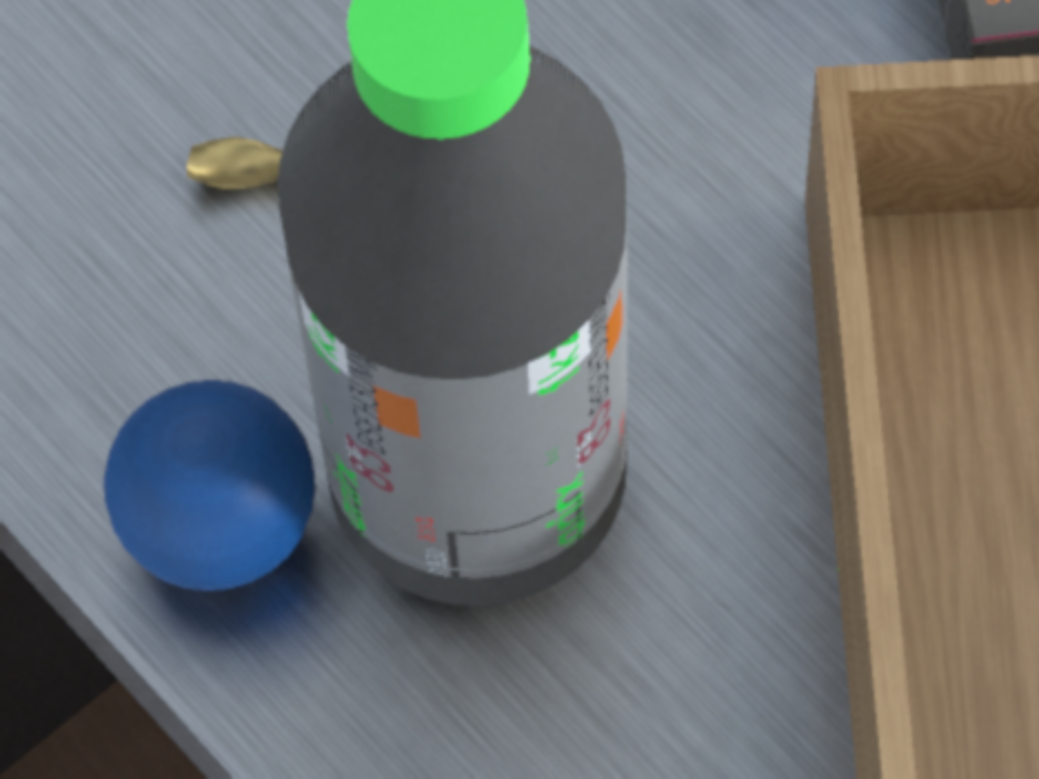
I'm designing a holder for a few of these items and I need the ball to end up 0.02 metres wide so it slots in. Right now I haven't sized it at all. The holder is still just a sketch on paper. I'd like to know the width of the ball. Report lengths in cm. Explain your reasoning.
Depth ≈ 73.2 cm
Endpoints: (105, 484), (314, 484)
Size in the image = 314 - 105 = 209 px
Focal length ≈ 3650 px
Physical size = depth * size in the image / focal length = 73.2 * 209 / 3650 = 4.2 cm
